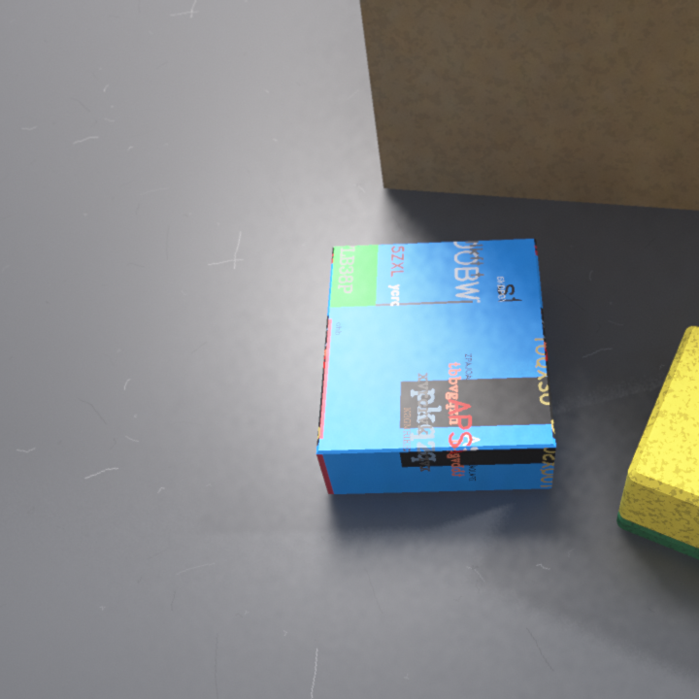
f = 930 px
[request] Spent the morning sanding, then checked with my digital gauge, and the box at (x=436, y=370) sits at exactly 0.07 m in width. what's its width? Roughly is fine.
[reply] 0.07 m wide.
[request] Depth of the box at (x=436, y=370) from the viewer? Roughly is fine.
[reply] The depth is 0.29 m.
